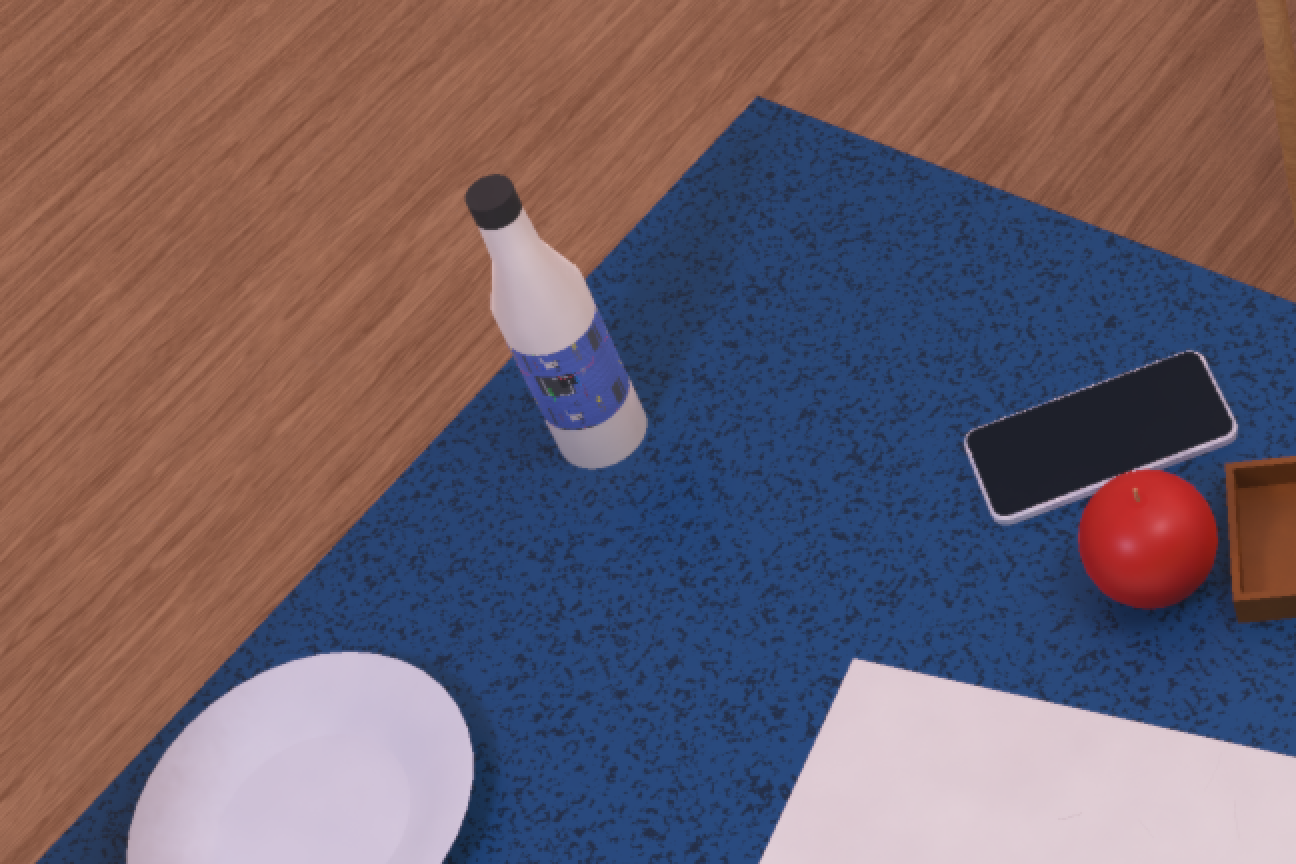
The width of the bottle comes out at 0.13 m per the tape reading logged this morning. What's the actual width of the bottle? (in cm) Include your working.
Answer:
Actual span = 13.0 cm, as given
Answer: 13.0 cm
